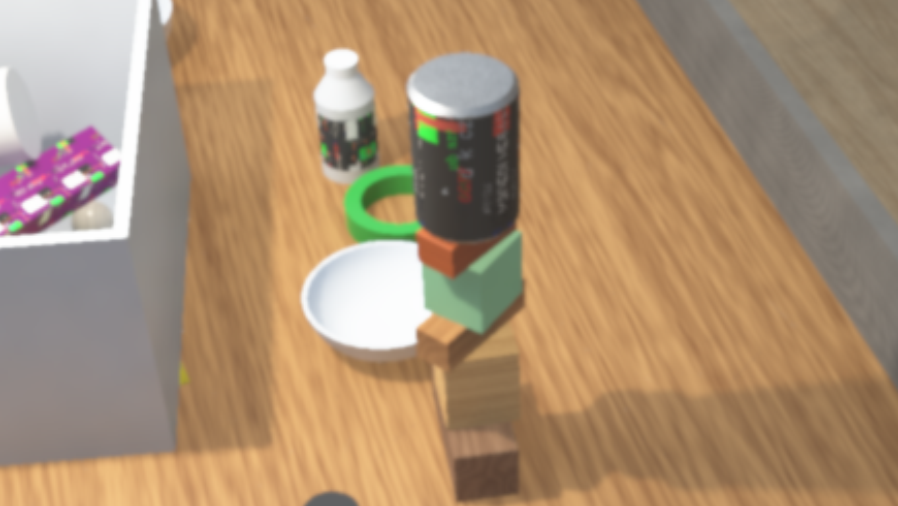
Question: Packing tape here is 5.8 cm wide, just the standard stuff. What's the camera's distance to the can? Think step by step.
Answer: Physical span ≈ 12.5 cm
Edges: (463, 54), (463, 242)
Span in pixels = 242 - 54 = 188 px
Focal length ≈ 1570 px
Depth = focal length · physical span / span in pixels = 1570 · 12.5 / 188 = 104.4 cm
